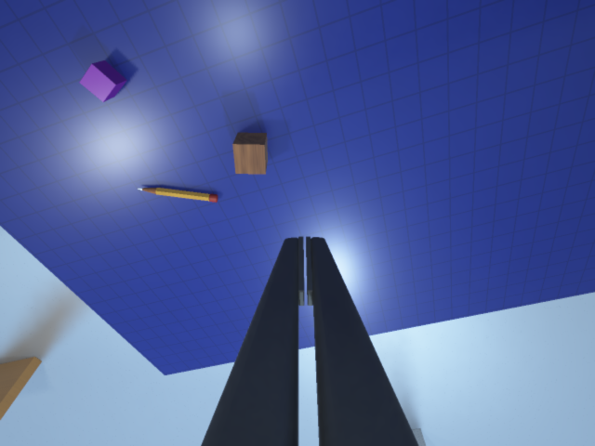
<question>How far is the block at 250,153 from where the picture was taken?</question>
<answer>I'd estimate 32.5 cm.</answer>
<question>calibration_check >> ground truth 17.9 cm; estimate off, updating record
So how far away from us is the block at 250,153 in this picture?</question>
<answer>17.9 cm from the camera.</answer>
